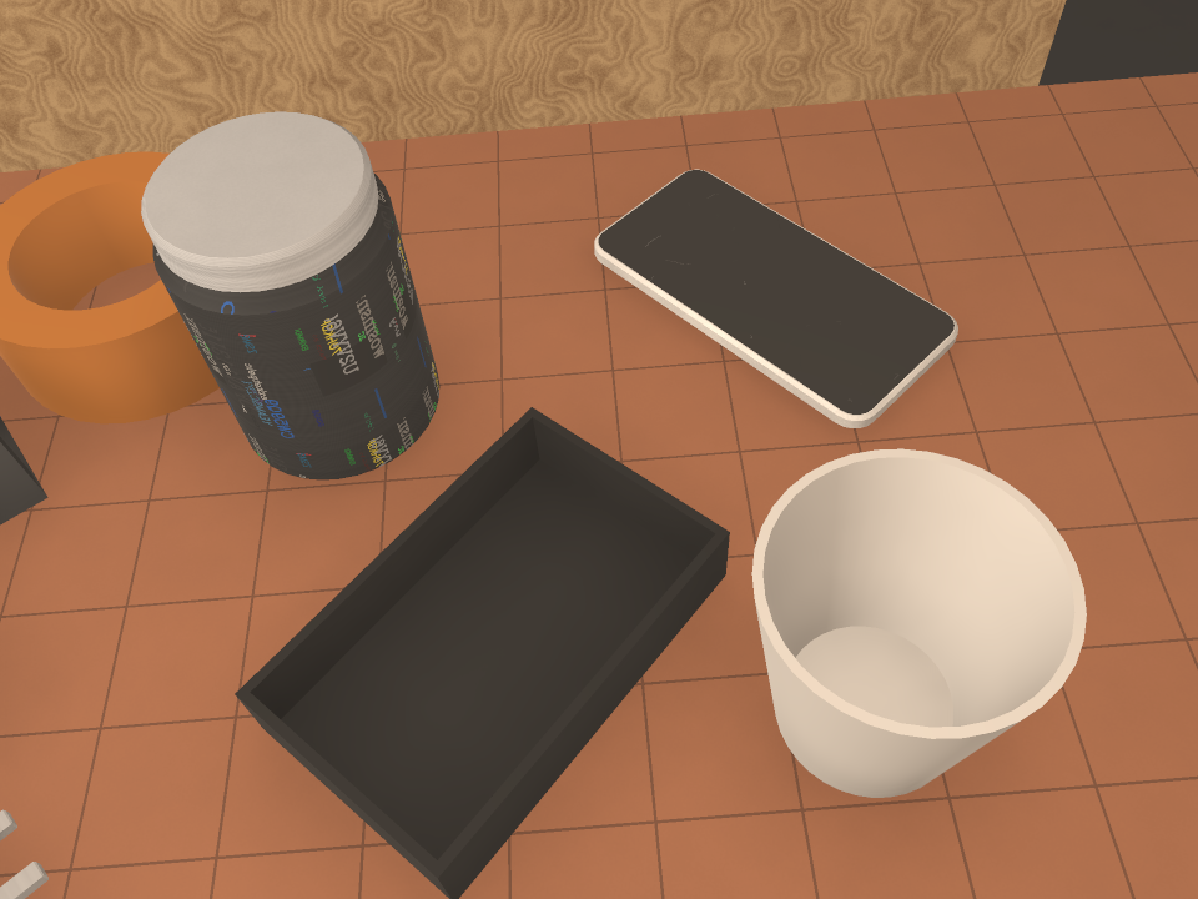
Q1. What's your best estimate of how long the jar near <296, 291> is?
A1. Roughly 0.136 m

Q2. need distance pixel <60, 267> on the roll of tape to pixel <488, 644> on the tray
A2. Roughly 0.269 m

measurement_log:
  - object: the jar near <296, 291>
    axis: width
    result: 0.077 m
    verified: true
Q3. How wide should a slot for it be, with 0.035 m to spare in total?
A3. 0.112 m

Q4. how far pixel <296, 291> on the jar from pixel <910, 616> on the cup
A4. Roughly 0.226 m

